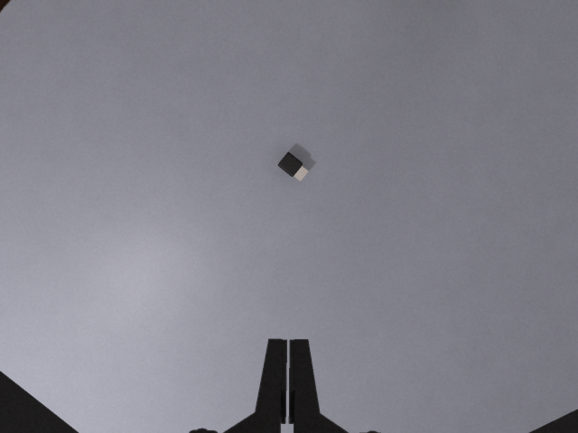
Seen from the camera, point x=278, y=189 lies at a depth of 0.4 m.
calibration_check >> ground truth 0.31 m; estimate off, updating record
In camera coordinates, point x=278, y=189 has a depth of 0.31 m.
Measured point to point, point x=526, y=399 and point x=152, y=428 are 0.39 m apart.
